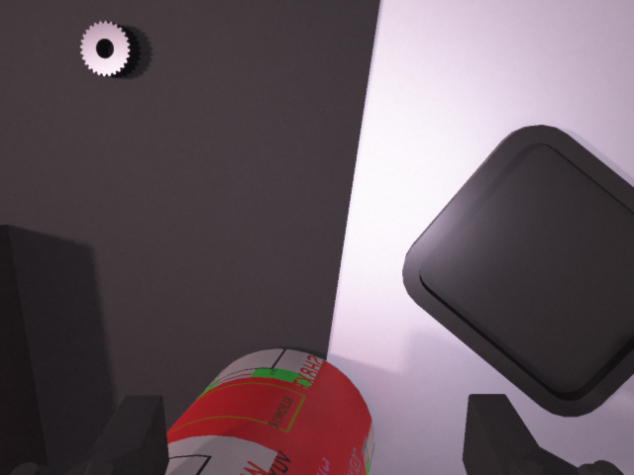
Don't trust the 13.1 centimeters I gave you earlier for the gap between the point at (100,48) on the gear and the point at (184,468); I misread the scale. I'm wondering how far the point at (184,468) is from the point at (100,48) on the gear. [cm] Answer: Roughly 16.7 centimeters.
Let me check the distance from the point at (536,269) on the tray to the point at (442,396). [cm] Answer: Roughly 6.3 centimeters.
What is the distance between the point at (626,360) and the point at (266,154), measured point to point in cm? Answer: Roughly 15.4 centimeters.
